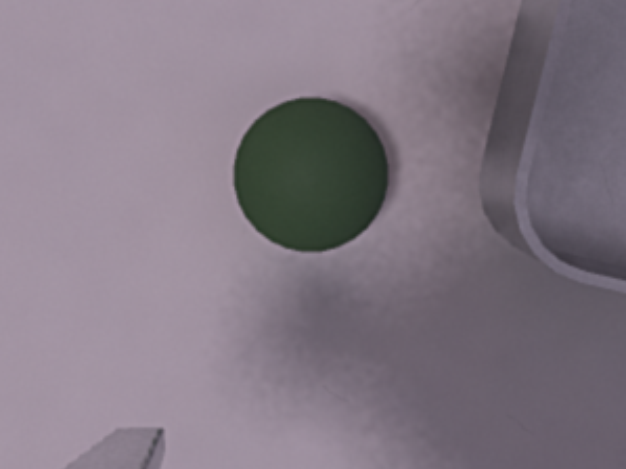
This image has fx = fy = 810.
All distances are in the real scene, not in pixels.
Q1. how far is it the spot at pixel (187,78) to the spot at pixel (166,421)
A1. 9.8 cm

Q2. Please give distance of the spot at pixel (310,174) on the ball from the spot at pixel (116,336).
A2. 8.3 cm

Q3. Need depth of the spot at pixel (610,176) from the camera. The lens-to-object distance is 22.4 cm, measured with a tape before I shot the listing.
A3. 22.4 cm

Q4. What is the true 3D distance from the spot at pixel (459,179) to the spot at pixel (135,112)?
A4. 9.3 cm

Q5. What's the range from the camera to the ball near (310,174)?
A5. 18.7 cm

